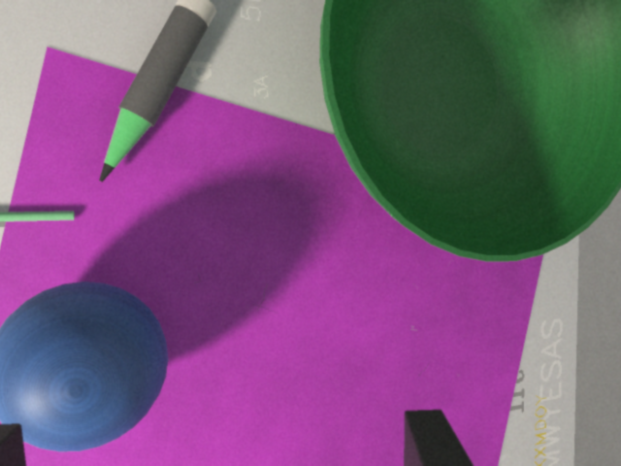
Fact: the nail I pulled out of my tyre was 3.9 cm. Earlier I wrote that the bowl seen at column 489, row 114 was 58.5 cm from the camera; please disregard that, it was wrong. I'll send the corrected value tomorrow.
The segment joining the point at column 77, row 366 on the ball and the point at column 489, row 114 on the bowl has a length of 25.4 cm.
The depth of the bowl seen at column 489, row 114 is 31.2 cm.
